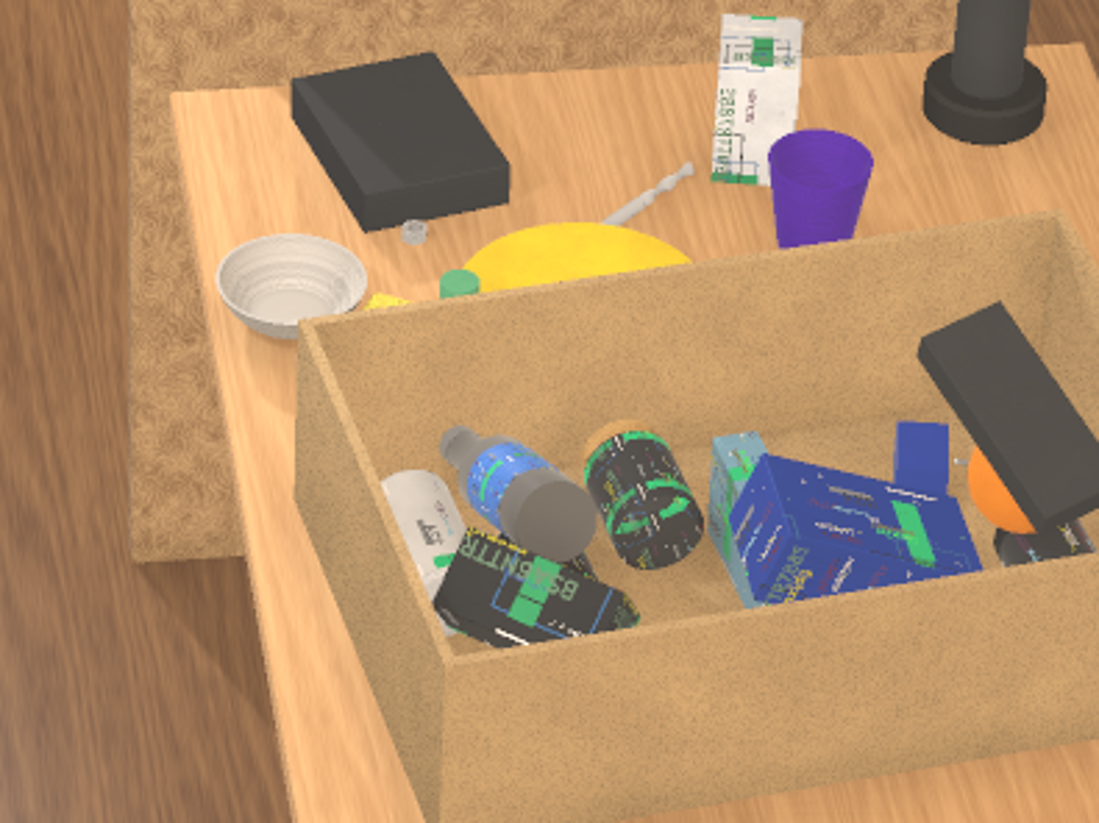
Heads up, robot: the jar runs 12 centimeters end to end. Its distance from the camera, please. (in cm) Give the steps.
Real size = 12.0 cm, as given
Endpoints: (606, 426), (674, 563)
Size in the image = sqrt((674 - 606)^2 + (563 - 426)^2) = 153 px
Focal length ≈ 5720 px
Depth = focal length * real size / size in the image = 5720 * 12.0 / 153 = 448.6 cm
